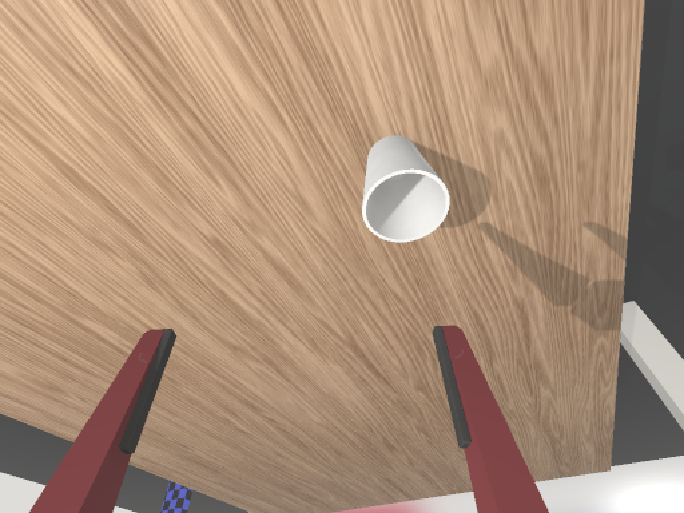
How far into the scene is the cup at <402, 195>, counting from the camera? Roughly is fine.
The cup at <402, 195> sits about 34 cm away.
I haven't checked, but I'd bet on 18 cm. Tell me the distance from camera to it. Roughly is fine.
Maybe 34 cm.
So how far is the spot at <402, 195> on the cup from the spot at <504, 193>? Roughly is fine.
The distance is about 12 cm.
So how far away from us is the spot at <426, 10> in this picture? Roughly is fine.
Its depth is about 27 cm.
